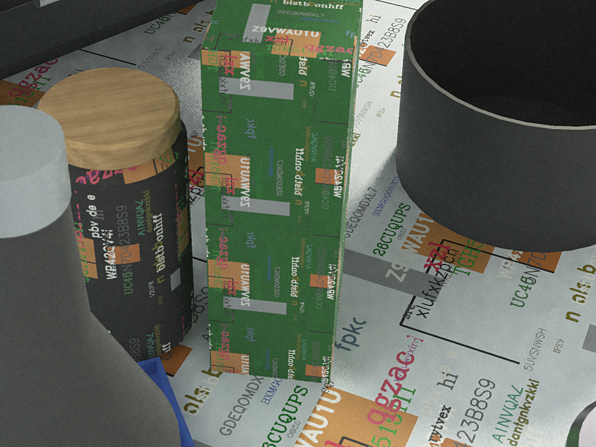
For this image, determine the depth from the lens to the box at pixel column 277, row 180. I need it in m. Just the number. 0.519
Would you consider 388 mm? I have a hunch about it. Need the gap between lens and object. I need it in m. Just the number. 0.519
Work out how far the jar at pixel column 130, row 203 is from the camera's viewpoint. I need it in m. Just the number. 0.535
